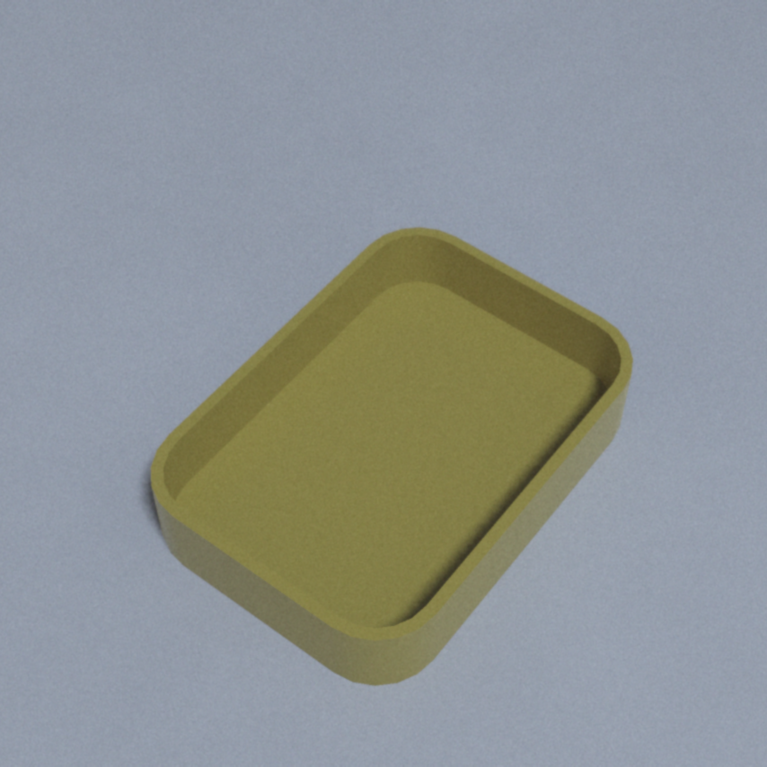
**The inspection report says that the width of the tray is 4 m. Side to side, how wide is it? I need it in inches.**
Roughly 4 inches. The 4 m figure must have the wrong number or unit.

